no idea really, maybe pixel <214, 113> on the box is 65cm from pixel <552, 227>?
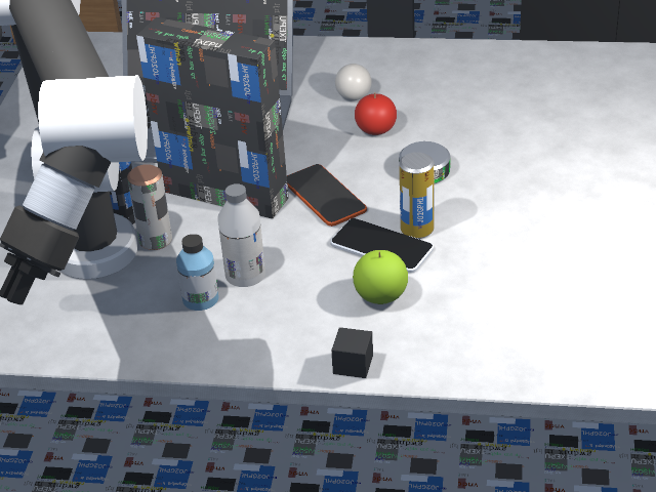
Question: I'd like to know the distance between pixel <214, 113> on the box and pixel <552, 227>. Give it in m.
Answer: 0.56 meters.

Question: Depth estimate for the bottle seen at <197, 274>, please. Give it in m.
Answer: 1.92 meters.

